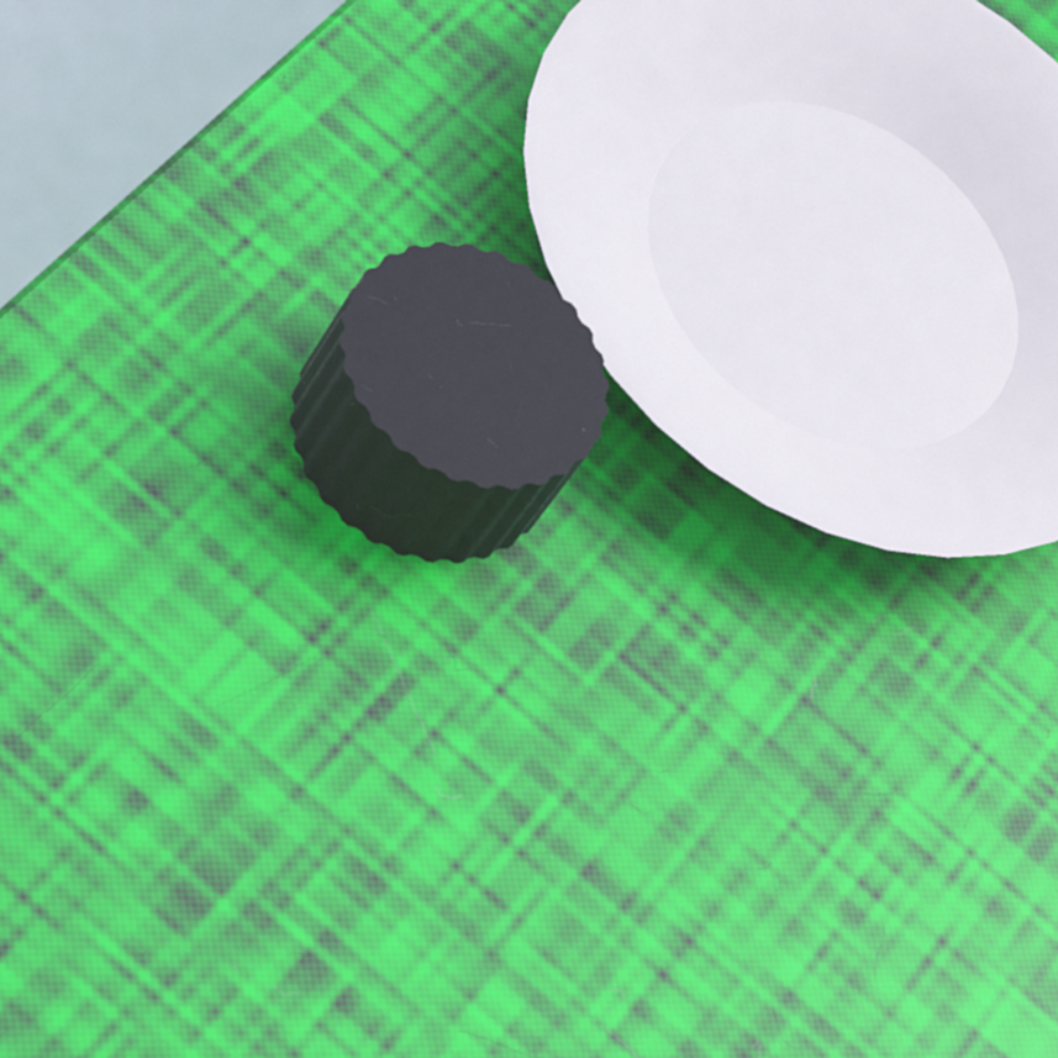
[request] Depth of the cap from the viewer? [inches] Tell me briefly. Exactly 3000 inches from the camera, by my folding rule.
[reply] That 3000 inches doesn't fit this picture. I'd estimate 30.9 inches.
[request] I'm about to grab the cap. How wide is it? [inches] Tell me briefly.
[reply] About 2.2 inches across.
